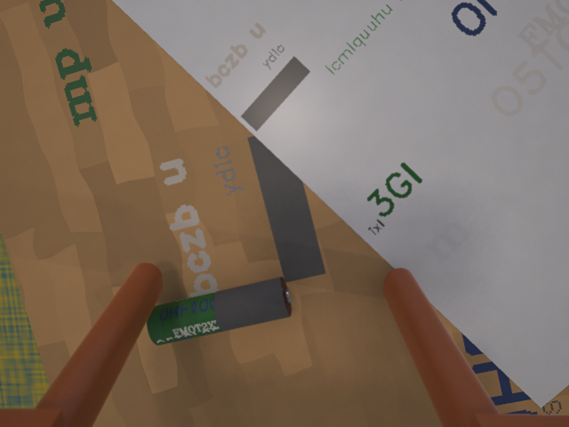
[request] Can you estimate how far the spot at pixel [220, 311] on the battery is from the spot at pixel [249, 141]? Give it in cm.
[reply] 6.1 centimeters.
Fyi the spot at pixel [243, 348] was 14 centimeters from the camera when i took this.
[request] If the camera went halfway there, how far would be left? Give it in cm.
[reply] 7 centimeters.
